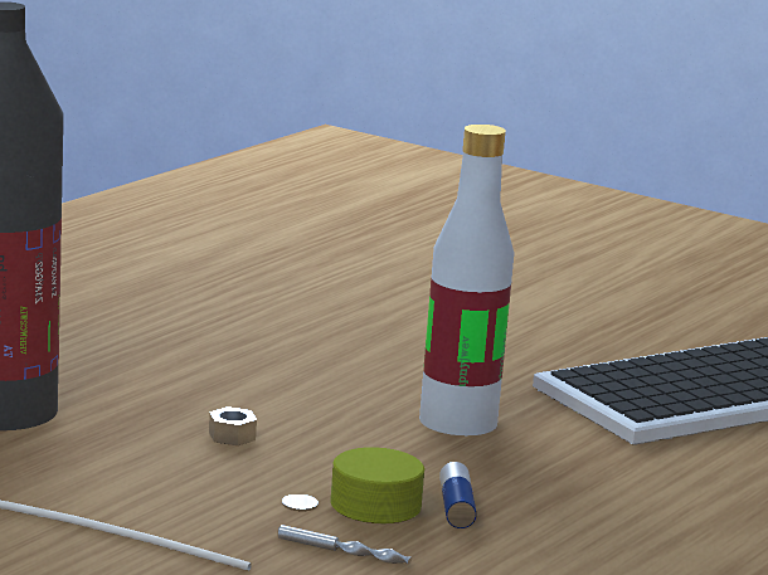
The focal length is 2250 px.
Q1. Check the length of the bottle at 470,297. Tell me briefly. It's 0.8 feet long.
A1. The overall length of the bottle at 470,297 works out to 0.8 feet.

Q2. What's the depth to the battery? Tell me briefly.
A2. In camera coordinates, the battery has a depth of 5.2 feet.

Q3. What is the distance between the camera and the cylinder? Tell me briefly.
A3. Measured from the camera, the cylinder is 5.2 feet away.

